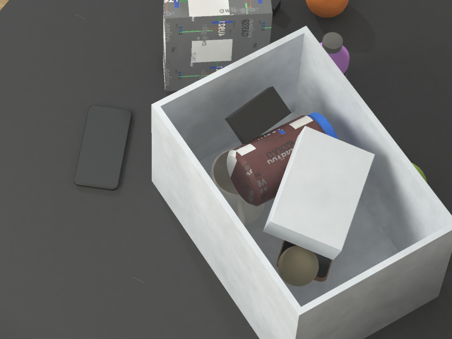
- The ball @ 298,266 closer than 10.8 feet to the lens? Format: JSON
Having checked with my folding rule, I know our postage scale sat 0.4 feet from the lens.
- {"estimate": true}
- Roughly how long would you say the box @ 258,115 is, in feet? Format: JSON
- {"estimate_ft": 0.3}
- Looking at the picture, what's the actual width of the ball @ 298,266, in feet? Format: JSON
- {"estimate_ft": 0.2}
